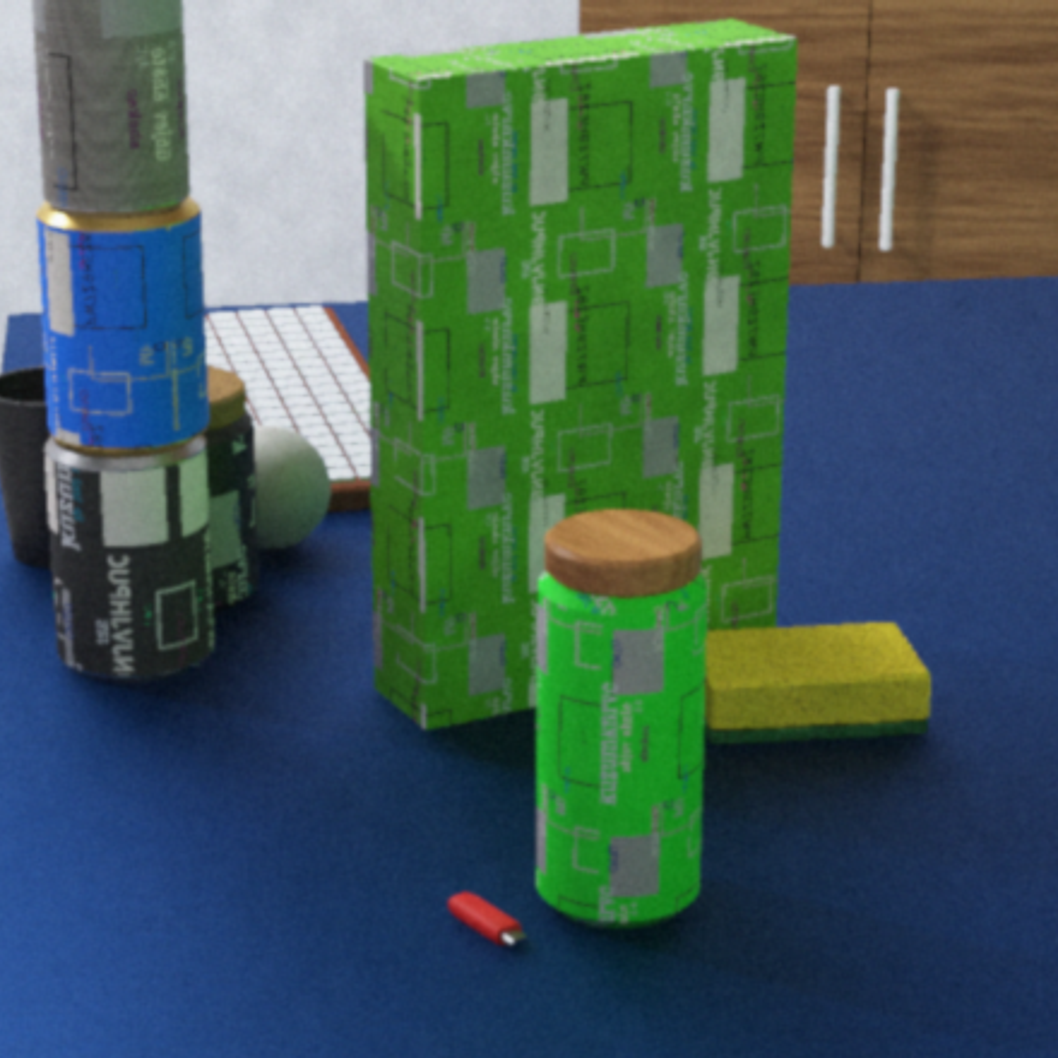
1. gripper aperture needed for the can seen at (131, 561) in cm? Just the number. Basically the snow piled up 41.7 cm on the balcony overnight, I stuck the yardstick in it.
7.1
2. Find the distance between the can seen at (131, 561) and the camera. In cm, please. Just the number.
131.7
